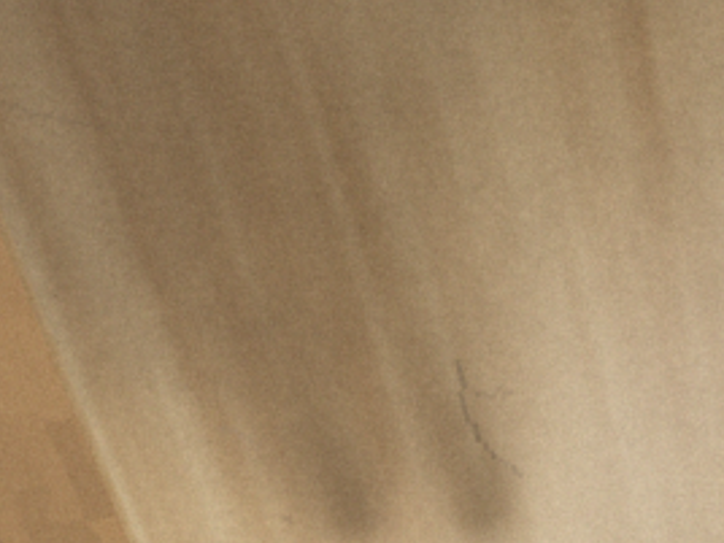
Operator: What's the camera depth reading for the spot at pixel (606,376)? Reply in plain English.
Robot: The spot at pixel (606,376) sits 10.5cm from the camera.
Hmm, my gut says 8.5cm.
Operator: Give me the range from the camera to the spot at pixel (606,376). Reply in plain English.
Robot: The z-distance from the camera to the spot at pixel (606,376) is 10.5cm.
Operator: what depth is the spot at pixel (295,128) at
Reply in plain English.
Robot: Seen from the camera, the spot at pixel (295,128) lies at a depth of 10.2cm.
